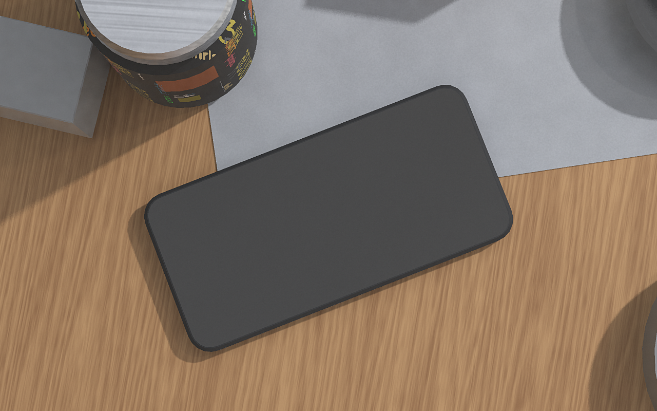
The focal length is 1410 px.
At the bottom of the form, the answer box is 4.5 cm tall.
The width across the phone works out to 7.3 cm.
